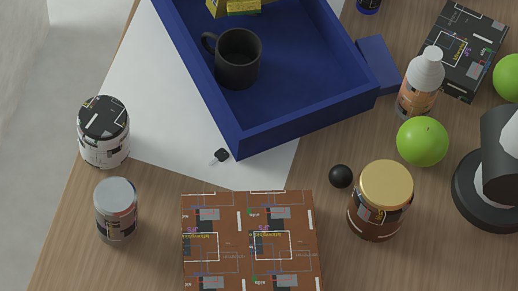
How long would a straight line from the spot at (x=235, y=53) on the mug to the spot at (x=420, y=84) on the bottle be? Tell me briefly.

roughly 33 centimetres

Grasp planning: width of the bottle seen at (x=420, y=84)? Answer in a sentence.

I'd put it at 6 centimetres.

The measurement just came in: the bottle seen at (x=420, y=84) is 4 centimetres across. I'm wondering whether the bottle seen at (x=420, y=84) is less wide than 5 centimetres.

Yes

